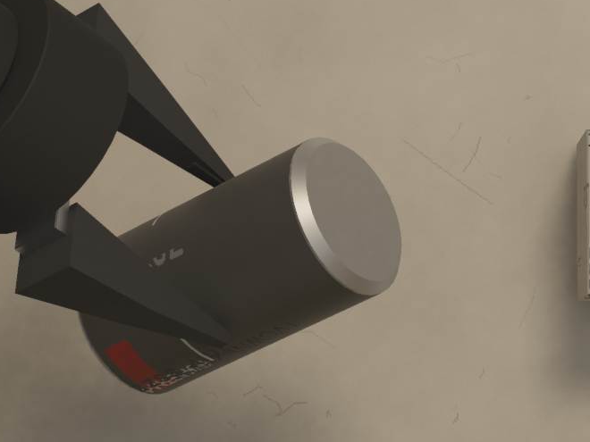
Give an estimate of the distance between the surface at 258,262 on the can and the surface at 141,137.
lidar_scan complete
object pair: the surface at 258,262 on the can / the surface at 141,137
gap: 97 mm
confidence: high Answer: 97 mm
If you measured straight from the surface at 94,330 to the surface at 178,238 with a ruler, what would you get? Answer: 69 mm
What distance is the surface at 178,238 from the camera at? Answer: 1349 mm
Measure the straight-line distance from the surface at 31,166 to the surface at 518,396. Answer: 412 mm
